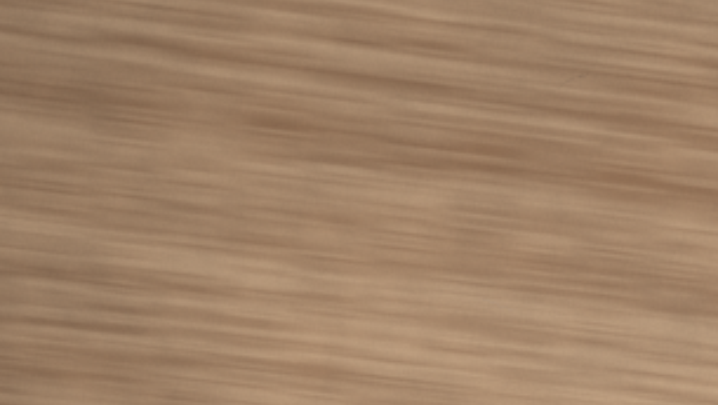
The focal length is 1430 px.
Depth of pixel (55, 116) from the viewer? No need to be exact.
About 15 inches from the camera.
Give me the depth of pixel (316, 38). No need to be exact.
That's 14 inches.
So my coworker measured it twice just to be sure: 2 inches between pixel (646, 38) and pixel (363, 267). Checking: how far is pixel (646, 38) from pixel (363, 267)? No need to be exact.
It comes to 2 inches.
